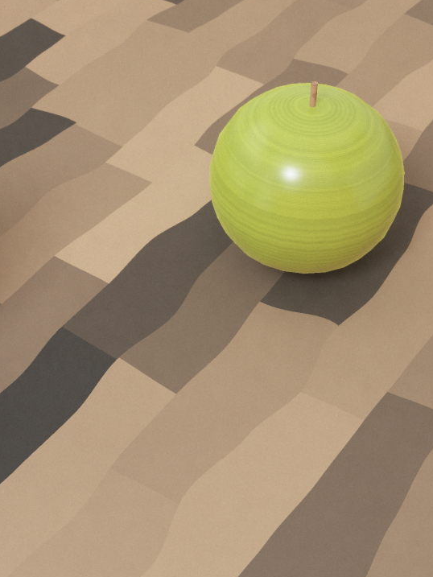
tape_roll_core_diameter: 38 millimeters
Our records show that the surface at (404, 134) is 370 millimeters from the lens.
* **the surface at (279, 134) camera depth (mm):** 279
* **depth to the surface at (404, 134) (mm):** 370
